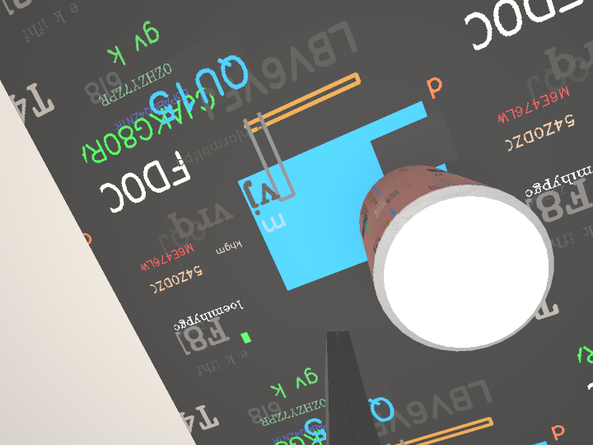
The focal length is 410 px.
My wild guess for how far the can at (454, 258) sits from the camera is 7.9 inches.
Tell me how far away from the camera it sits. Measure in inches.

6.6 inches

